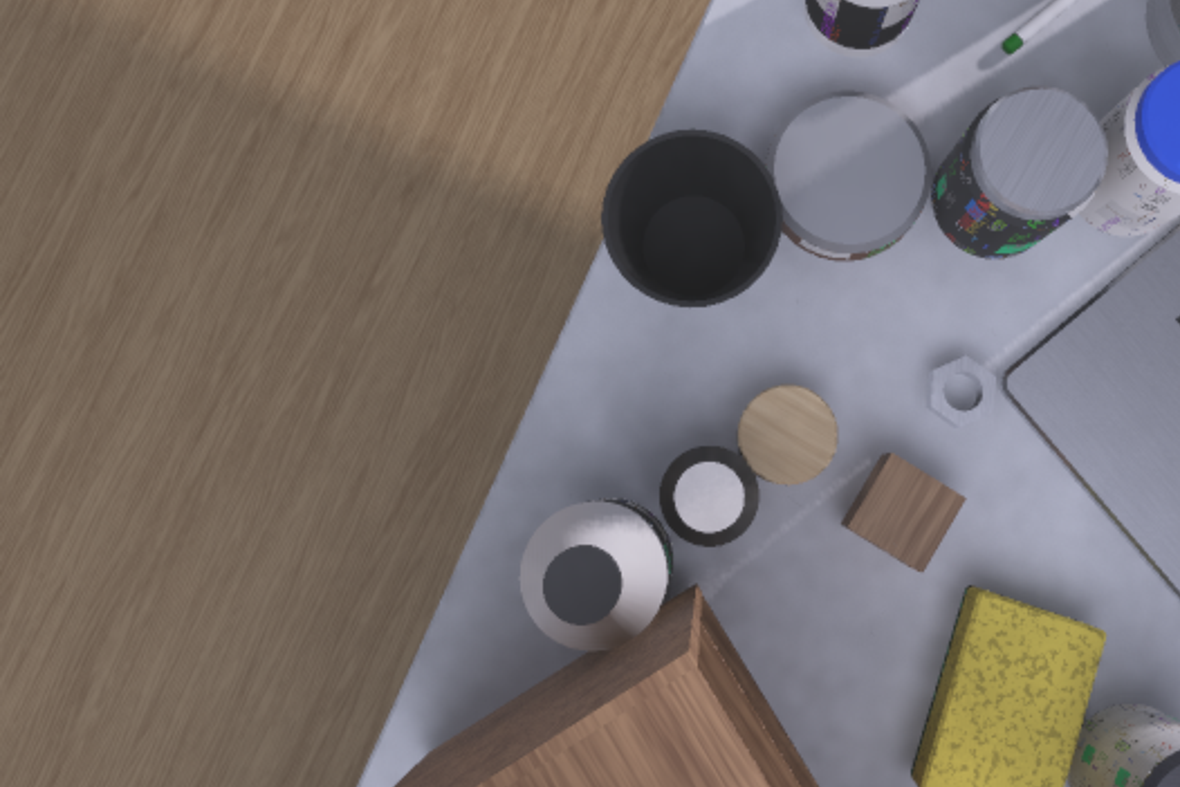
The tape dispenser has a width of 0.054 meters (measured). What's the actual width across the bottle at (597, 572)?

approx. 0.062 meters

